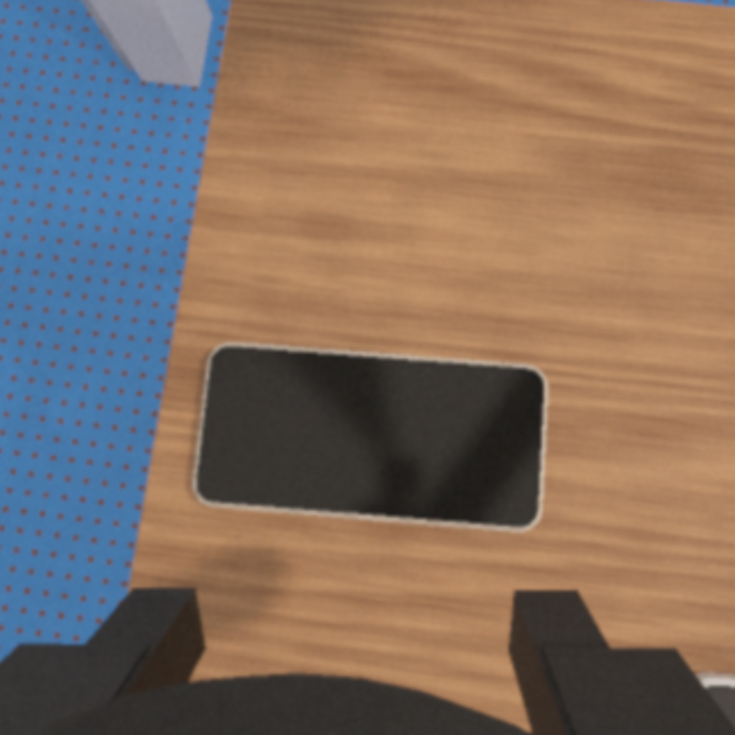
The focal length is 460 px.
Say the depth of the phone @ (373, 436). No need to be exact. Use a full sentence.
Relative to the camera, the phone @ (373, 436) sits at a depth of 19 cm.
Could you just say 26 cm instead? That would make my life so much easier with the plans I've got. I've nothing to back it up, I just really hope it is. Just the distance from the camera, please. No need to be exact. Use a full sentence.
Relative to the camera, the phone @ (373, 436) sits at a depth of 19 cm.
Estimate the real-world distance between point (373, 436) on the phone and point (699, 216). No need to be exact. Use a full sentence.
Taking depth into account, point (373, 436) on the phone and point (699, 216) are 18 cm apart.
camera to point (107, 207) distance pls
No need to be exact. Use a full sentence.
Point (107, 207) sits 128 cm from the camera.
